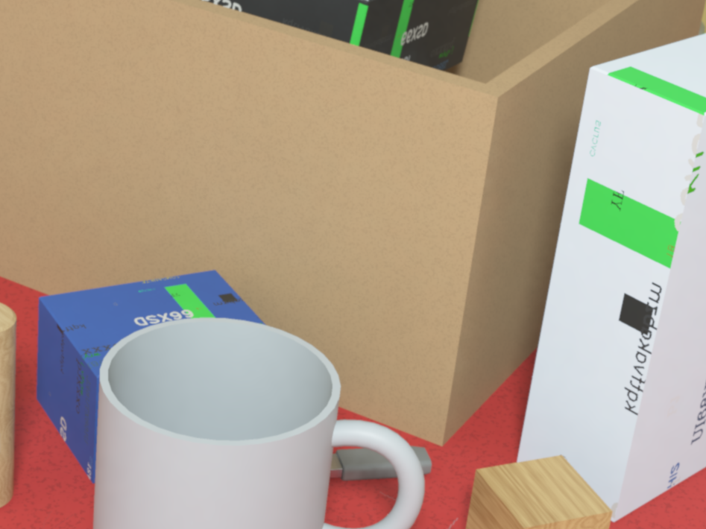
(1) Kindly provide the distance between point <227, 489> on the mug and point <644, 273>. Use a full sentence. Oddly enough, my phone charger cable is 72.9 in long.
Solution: As the crow flies, point <227, 489> on the mug to point <644, 273> is 7.6 in.
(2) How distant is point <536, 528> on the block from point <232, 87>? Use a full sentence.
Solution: As the crow flies, point <536, 528> on the block to point <232, 87> is 9.4 in.
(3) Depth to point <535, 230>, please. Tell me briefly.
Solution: The camera is separated from point <535, 230> by 30.5 in.
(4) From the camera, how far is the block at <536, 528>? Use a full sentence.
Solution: The z-distance from the camera to the block at <536, 528> is 25 in.
